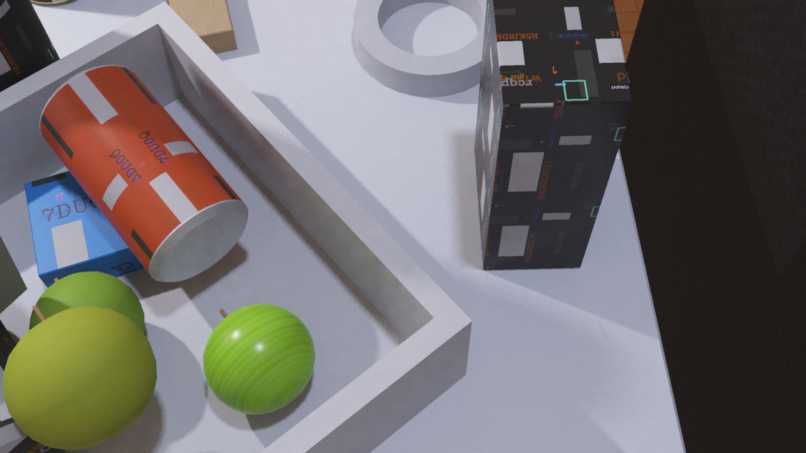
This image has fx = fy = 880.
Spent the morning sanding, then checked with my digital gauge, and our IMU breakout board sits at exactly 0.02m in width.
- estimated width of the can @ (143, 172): 0.06m.
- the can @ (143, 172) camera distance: 0.48m.
